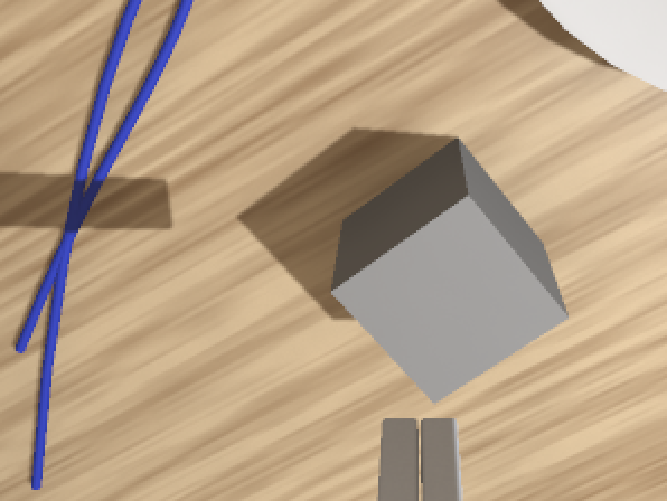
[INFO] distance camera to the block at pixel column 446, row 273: 24.2 cm.
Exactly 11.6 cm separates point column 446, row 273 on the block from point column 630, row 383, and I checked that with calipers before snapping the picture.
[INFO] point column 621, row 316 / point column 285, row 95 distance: 14.6 cm.
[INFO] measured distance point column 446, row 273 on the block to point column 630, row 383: 11.6 cm.
